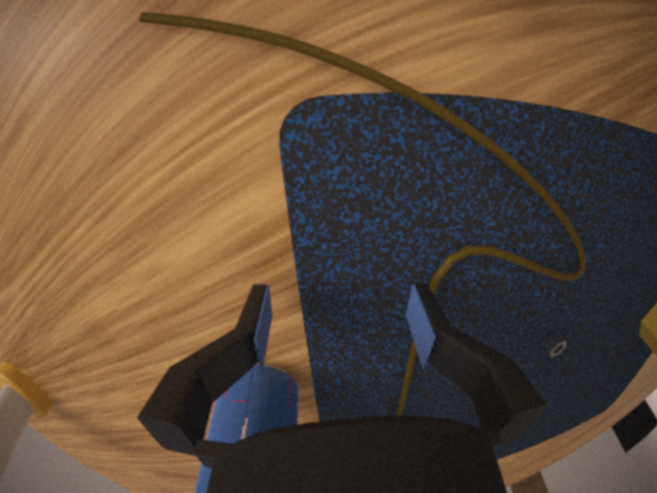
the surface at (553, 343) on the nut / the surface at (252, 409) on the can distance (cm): 22.1
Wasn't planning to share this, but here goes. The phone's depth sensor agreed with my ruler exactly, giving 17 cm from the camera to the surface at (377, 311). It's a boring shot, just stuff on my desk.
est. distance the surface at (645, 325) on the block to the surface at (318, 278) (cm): 39.5
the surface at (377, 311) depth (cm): 17
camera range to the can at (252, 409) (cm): 15.3
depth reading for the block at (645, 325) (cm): 21
